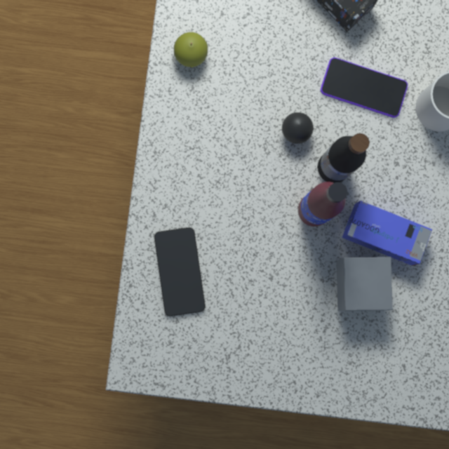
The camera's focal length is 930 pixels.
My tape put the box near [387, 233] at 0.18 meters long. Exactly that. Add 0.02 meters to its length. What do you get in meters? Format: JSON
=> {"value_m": 0.2}
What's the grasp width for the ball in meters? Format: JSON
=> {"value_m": 0.07}
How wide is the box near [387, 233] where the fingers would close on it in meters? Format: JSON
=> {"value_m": 0.09}
